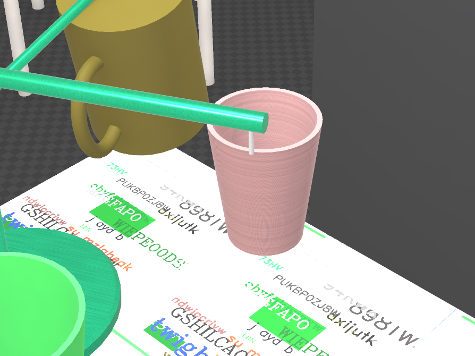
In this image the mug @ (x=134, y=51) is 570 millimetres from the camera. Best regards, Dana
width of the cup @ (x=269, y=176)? 48 millimetres
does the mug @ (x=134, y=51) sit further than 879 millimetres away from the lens no
